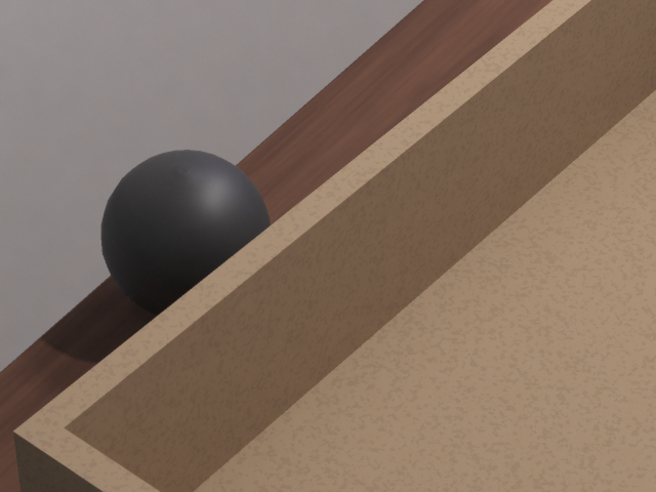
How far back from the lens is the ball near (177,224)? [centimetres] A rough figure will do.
Looks like 79 centimetres.
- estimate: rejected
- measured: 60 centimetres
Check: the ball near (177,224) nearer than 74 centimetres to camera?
Yes.
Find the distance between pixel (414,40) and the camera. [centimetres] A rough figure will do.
The depth is 71 centimetres.
